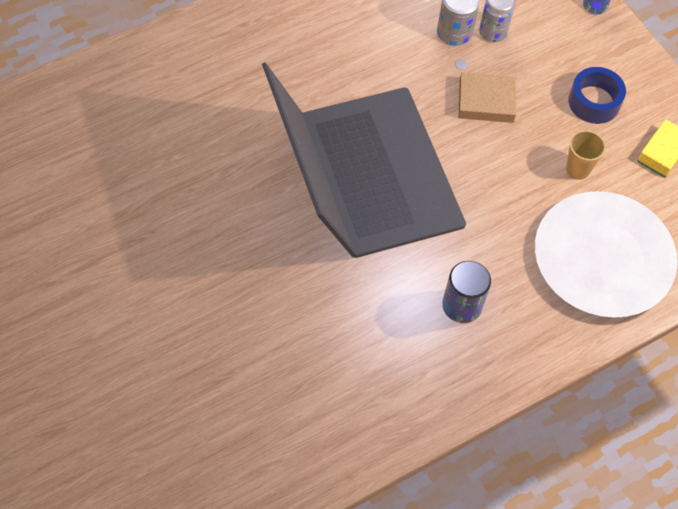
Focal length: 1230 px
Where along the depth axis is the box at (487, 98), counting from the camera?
About 242 cm.

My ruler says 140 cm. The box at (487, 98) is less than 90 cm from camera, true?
Nope.

